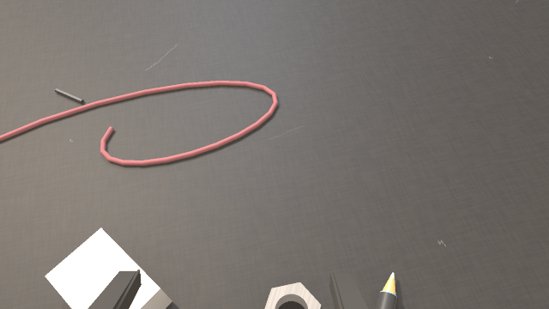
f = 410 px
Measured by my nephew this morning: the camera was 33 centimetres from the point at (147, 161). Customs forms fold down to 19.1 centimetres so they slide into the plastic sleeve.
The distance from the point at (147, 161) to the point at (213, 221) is 7.7 centimetres.
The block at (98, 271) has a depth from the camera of 25.5 centimetres.
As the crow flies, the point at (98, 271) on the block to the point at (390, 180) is 21.5 centimetres.
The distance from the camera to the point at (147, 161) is 33 centimetres.
